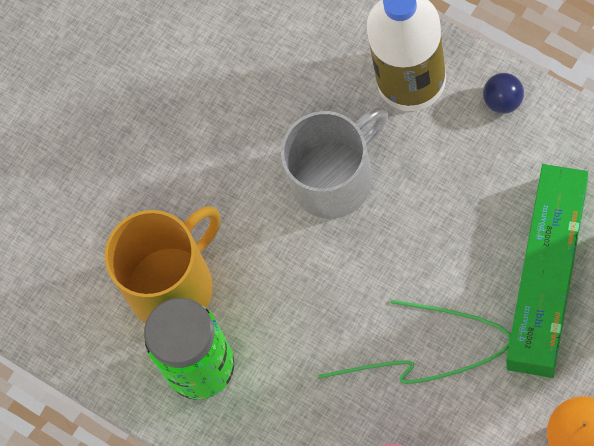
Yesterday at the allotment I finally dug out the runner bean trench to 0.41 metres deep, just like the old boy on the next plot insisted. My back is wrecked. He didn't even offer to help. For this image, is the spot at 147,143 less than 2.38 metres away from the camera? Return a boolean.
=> True
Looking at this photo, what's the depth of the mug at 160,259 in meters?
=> 2.02 metres.
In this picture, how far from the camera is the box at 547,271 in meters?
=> 1.94 metres.
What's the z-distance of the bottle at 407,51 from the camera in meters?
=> 1.92 metres.
